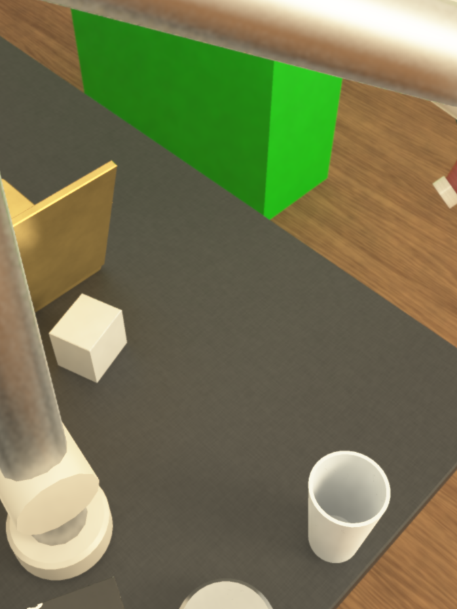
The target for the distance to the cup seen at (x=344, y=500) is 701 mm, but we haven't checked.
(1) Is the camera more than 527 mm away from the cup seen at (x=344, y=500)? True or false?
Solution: true
